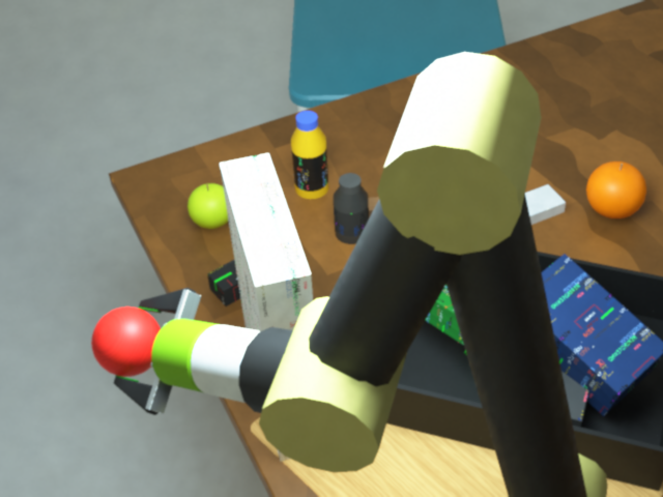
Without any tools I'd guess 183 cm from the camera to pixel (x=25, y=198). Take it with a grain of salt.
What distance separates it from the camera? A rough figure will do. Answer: 247 cm
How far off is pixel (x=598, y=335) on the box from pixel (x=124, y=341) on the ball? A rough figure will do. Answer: 55 cm
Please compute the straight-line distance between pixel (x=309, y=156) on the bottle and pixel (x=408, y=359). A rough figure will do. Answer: 34 cm
